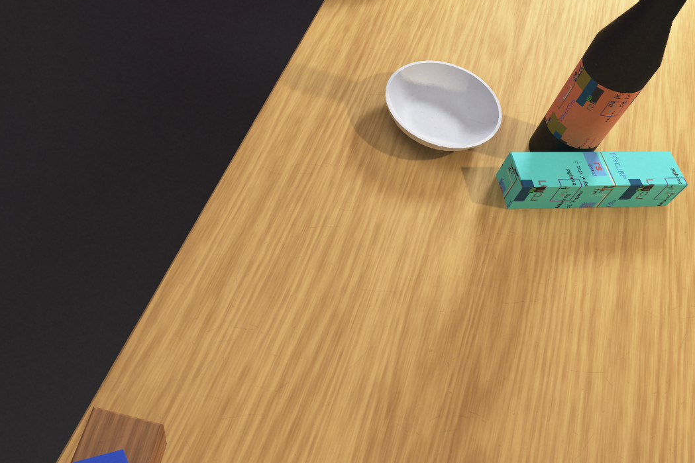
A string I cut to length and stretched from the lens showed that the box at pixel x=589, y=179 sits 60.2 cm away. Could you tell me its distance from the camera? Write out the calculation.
Depth = 60.2 cm (given)
There's nothing to calculate: the depth is 60.2 cm.
